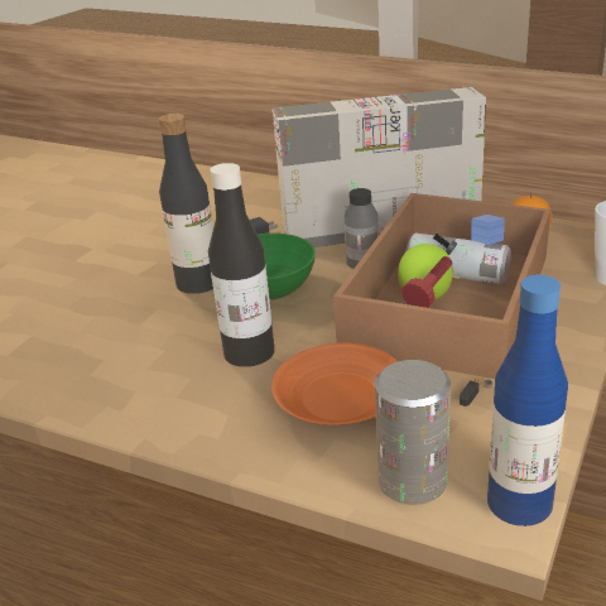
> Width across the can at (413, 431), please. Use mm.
63 millimeters.
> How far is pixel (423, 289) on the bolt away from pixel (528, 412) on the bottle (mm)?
305 millimeters.
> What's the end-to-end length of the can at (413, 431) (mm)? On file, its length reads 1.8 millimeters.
It looks closer to 132 millimeters, so I'd double-check that 1.8 millimeters.
